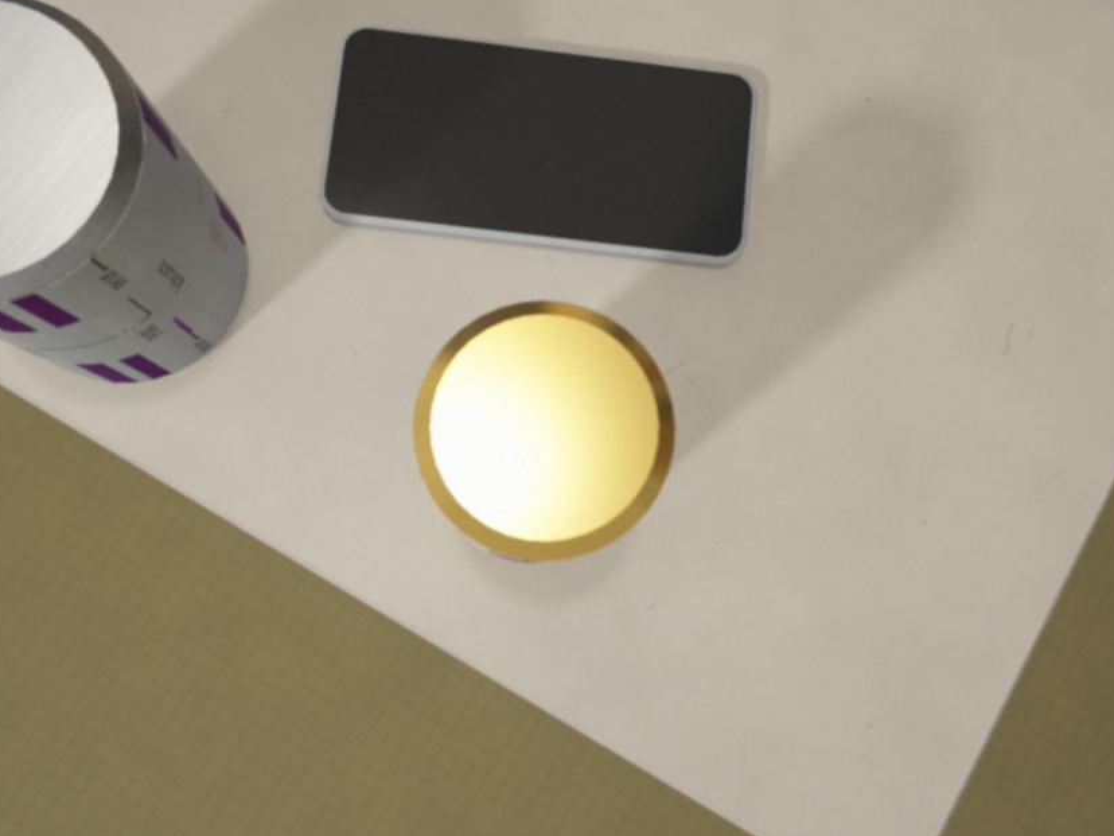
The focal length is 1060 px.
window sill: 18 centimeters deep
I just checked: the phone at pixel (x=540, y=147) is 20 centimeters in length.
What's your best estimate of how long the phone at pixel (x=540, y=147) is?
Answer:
20 centimeters
